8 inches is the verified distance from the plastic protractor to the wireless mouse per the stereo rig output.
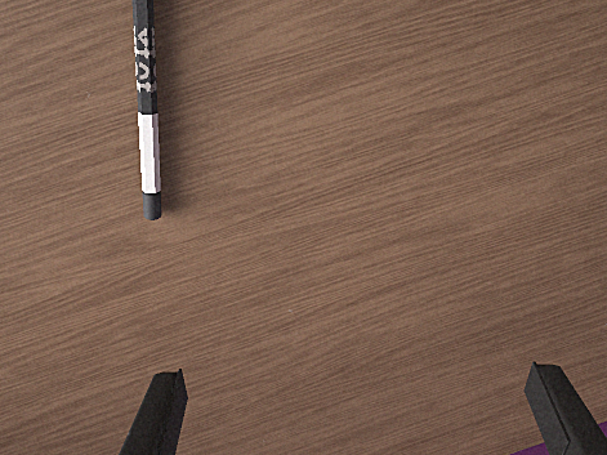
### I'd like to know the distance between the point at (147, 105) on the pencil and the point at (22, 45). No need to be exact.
Roughly 2 inches.

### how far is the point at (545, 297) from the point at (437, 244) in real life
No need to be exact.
That's roughly 3 inches.

